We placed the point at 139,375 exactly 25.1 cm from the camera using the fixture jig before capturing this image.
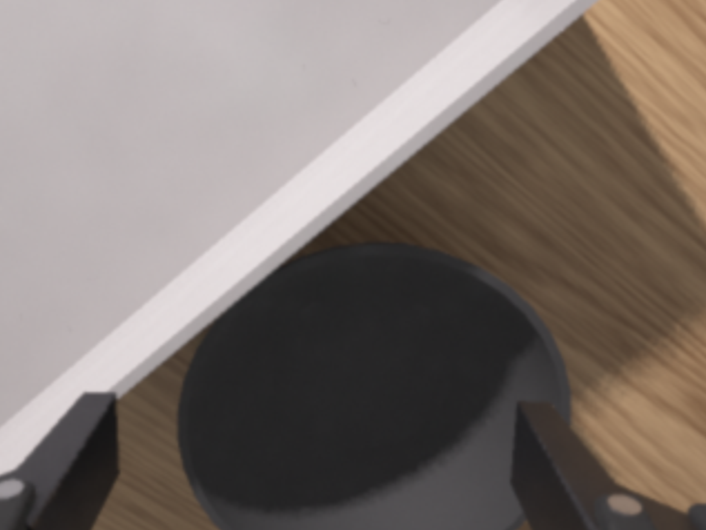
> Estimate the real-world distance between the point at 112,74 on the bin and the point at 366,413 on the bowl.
approx. 19.9 cm
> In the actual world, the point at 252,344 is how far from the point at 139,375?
approx. 7.8 cm
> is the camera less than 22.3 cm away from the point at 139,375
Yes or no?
no
